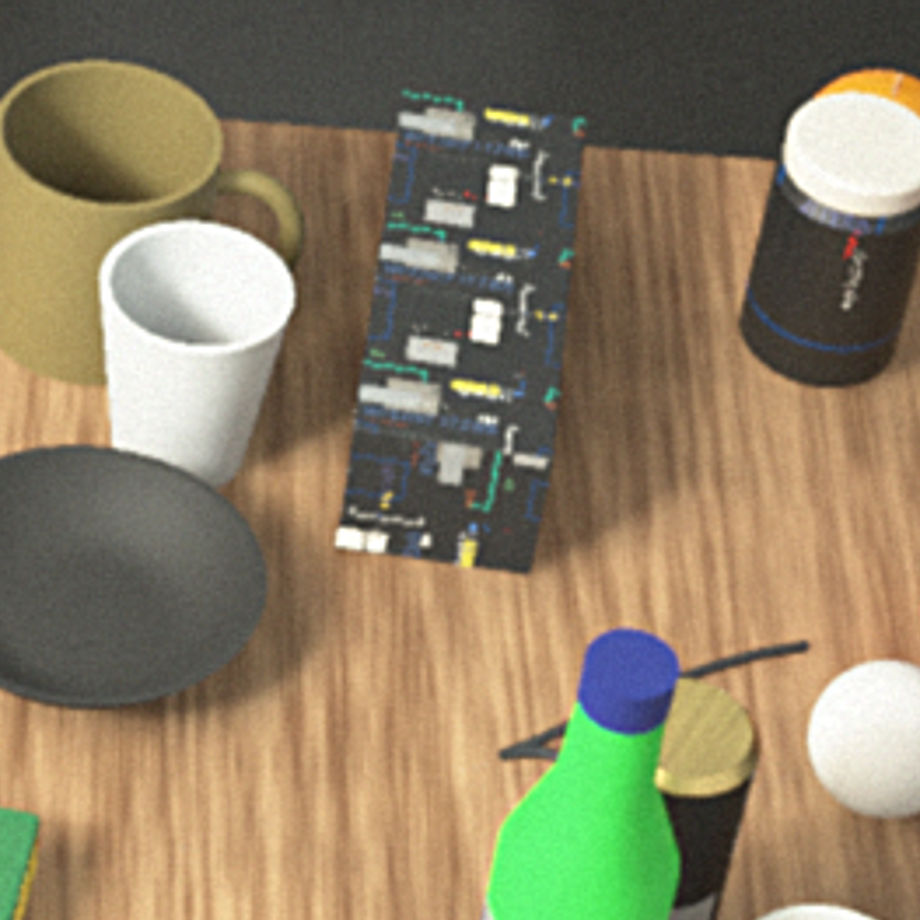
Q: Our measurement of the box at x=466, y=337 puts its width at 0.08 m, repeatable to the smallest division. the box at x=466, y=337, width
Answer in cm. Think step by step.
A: Physical span = 8.0 cm (as stated)
There's nothing to calculate: the width is 8.0 cm.
